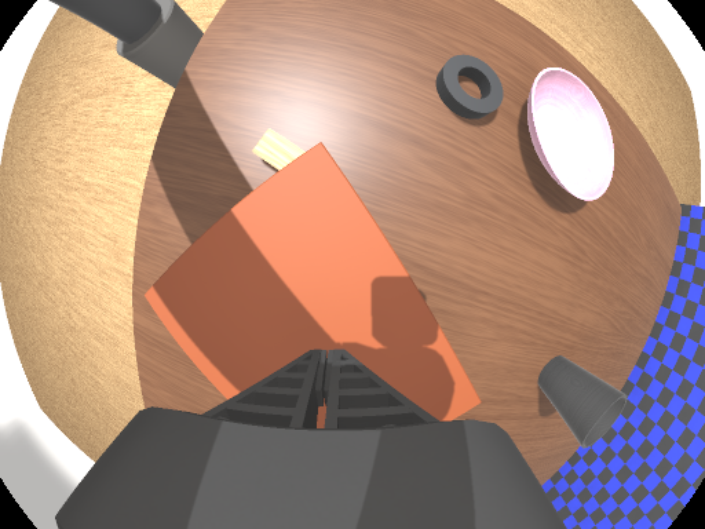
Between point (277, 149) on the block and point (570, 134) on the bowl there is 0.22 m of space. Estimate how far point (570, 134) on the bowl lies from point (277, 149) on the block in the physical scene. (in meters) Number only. 0.22
